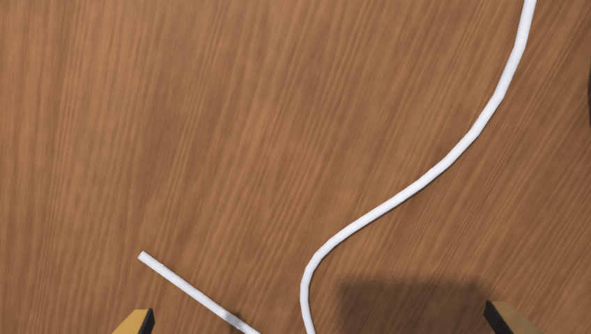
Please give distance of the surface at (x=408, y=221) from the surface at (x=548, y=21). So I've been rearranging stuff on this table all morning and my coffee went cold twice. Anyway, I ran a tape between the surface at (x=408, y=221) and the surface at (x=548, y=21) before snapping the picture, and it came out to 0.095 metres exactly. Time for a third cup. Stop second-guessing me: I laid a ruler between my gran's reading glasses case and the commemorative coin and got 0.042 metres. 0.095 metres
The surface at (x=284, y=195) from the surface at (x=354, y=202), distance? roughly 0.031 metres
